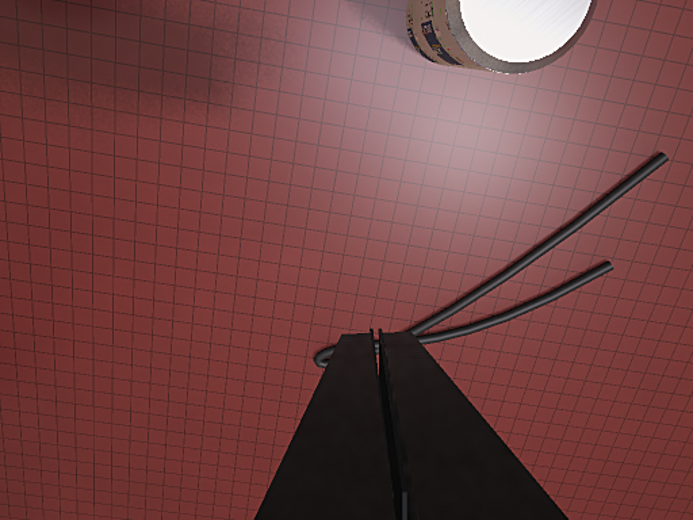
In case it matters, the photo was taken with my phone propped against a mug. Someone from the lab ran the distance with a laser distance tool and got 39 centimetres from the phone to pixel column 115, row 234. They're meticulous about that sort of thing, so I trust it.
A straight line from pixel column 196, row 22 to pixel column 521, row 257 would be 28 centimetres long.
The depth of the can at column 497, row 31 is 20 centimetres.
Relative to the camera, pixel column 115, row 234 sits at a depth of 39 centimetres.
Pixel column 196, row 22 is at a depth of 34 centimetres.
